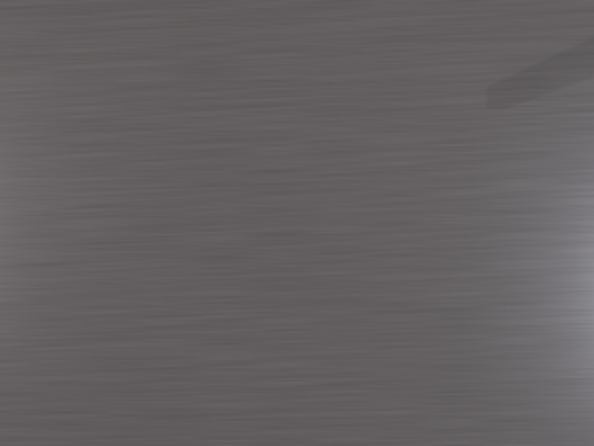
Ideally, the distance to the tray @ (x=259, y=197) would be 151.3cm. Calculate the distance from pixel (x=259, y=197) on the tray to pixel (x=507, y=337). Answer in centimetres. 7.1
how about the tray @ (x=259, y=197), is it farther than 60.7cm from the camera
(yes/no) no
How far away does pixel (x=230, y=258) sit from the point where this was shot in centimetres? 19.6
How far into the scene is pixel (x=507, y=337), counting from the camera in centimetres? 20.2
